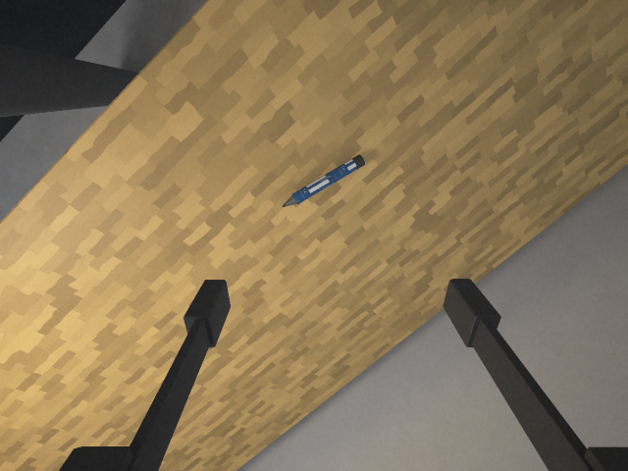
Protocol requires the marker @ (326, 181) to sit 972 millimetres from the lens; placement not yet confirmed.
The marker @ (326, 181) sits 387 millimetres from the camera.
